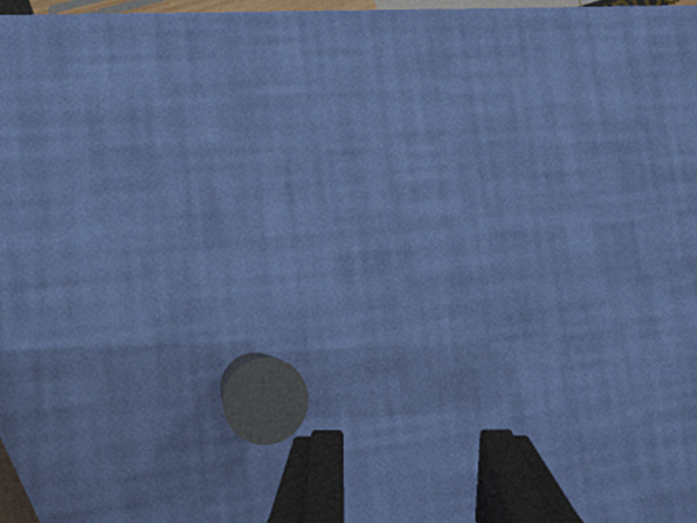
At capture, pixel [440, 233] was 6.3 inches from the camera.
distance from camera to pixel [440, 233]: 6.3 inches
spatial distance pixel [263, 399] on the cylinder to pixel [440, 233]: 2.6 inches
